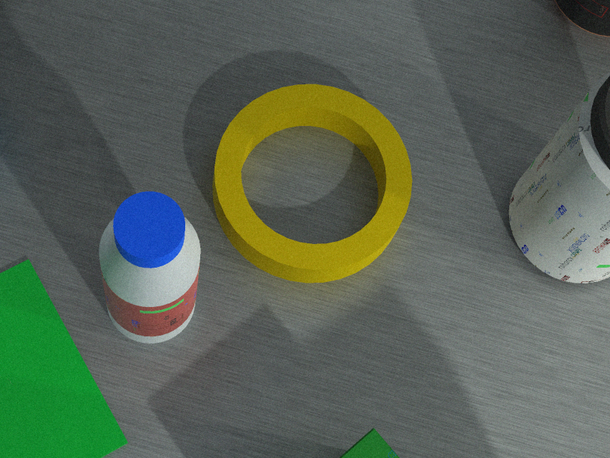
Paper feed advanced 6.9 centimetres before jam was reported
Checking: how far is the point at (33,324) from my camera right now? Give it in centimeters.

59.2 centimetres.

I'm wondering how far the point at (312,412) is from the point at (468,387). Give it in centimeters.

8.3 centimetres.

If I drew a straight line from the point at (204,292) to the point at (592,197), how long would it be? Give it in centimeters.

20.2 centimetres.

